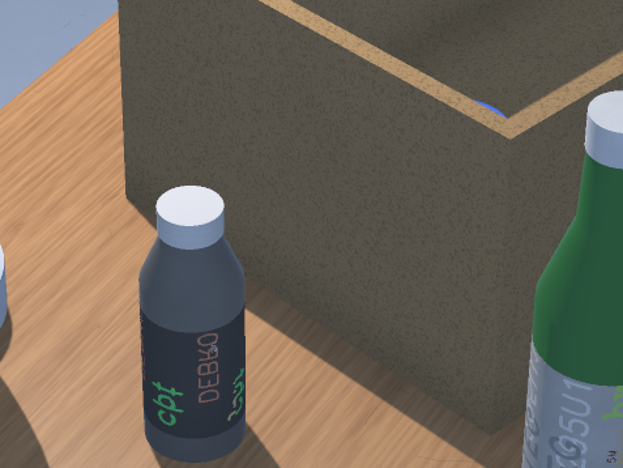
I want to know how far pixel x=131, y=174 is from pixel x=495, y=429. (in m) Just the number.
0.255
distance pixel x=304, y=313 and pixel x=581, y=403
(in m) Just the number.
0.24
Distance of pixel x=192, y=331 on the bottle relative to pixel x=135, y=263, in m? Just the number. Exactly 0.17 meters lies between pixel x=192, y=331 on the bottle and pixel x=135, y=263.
0.17
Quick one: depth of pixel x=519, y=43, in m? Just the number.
1.441
